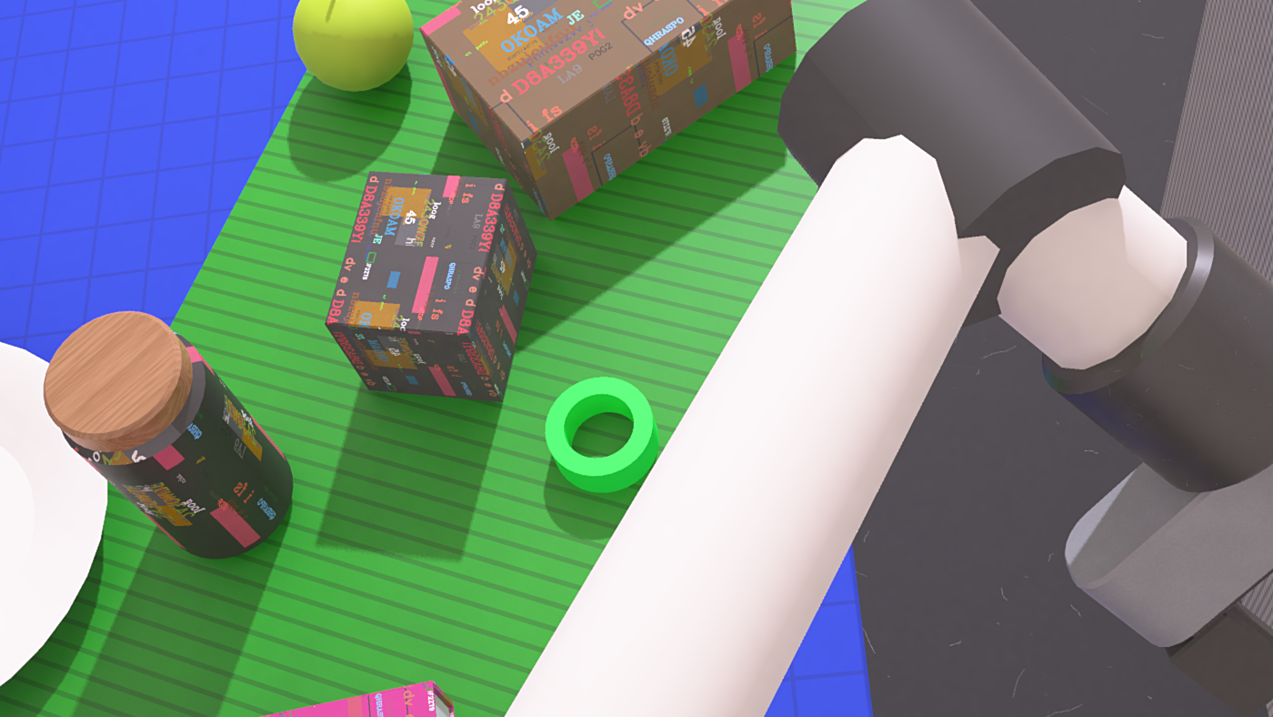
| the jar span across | 0.06 meters |
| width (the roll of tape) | 0.05 meters |
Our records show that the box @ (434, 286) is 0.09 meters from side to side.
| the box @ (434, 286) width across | 0.09 meters |
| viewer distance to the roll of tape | 0.74 meters |
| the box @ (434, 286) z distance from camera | 0.72 meters |
